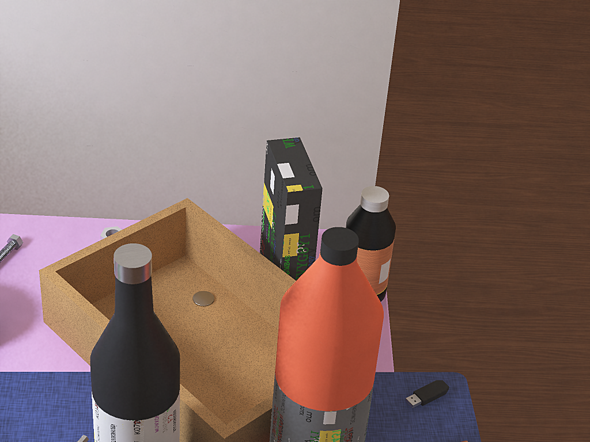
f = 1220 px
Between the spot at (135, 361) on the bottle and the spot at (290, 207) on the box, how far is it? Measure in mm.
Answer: 326
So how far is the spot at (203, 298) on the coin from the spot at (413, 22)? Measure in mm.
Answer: 2196
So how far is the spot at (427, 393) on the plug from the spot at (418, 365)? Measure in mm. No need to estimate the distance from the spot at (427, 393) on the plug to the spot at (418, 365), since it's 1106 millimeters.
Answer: 1106
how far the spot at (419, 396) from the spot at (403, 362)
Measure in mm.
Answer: 1112
